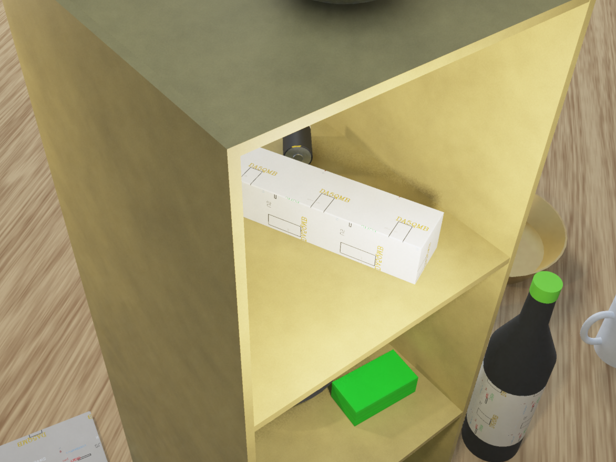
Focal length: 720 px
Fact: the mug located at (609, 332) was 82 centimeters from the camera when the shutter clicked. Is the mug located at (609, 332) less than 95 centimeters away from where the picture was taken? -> Yes.
